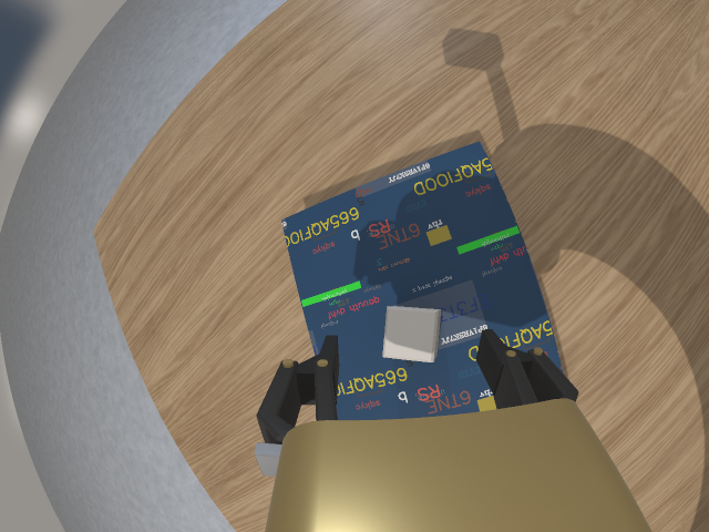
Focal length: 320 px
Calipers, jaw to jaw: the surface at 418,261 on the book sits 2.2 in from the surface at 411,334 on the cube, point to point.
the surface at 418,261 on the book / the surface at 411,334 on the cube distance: 2.2 in
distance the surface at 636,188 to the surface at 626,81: 4.7 in
